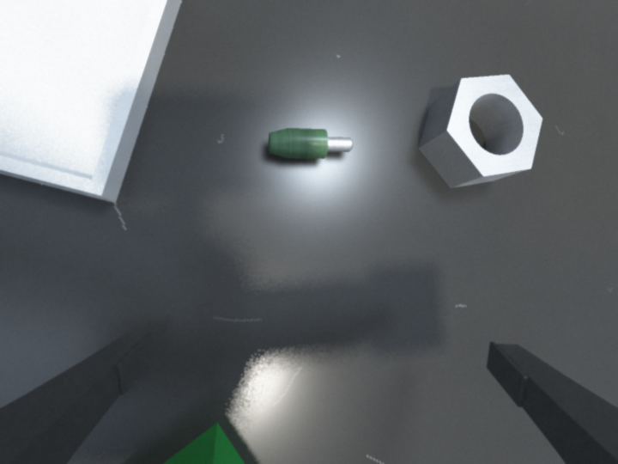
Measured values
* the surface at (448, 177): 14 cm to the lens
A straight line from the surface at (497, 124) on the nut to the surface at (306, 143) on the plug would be 8 cm long.
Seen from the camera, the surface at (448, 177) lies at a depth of 14 cm.
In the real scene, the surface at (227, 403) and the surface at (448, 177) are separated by 12 cm, point to point.
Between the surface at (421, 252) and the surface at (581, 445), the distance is 8 cm.
